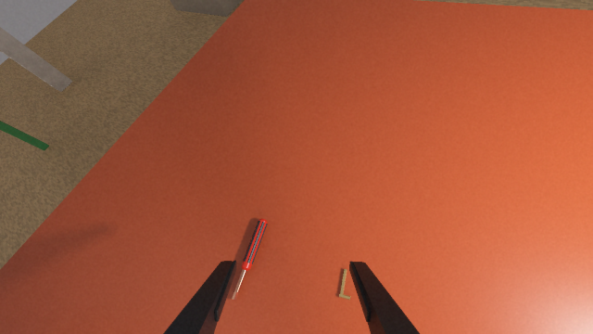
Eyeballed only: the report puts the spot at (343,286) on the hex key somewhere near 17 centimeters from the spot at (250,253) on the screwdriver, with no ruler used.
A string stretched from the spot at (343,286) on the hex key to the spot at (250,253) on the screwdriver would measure 13 centimeters.
